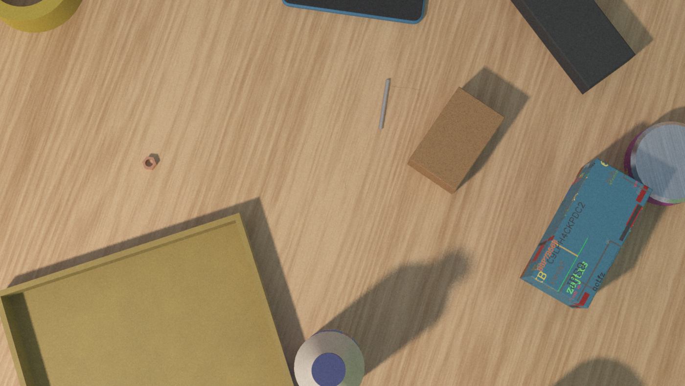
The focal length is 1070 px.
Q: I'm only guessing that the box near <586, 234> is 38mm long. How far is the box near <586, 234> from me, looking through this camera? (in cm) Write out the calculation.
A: True span ≈ 14.1 cm
Edge pixels: (551, 296), (621, 172)
Span in pixels = √((621 − 551)² + (296 − 172)²) = 142 px
Depth = focal length × true span / span in pixels = 1070 × 14.1 / 142 = 106.2 cm
